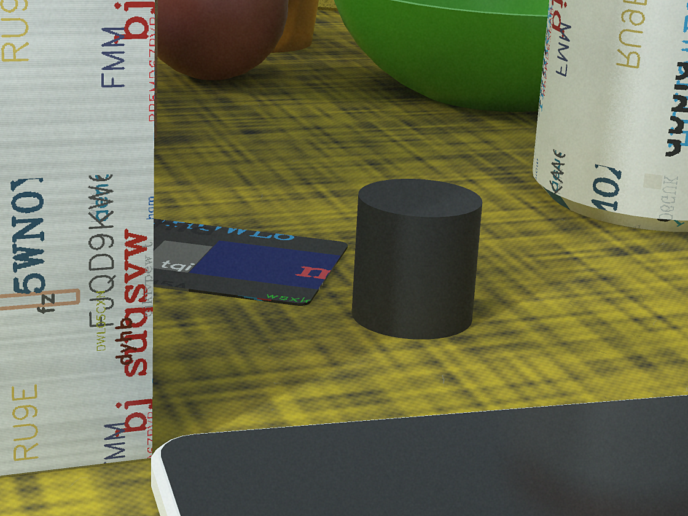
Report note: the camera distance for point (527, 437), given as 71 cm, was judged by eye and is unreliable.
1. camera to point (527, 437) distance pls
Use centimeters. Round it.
32 cm
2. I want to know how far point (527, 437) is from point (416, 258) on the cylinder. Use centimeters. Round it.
8 cm
